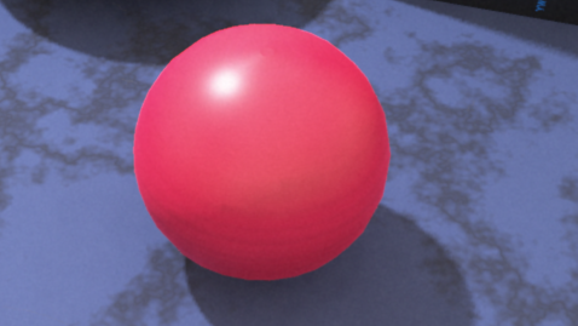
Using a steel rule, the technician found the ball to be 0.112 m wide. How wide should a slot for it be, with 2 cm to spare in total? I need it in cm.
13.2 cm

